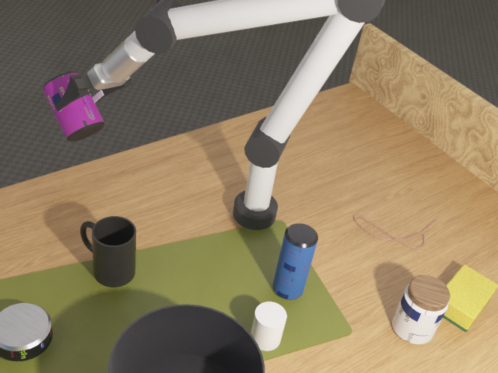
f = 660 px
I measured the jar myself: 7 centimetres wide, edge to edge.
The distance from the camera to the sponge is 113 centimetres.
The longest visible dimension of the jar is 11 centimetres.
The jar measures 7 centimetres across.
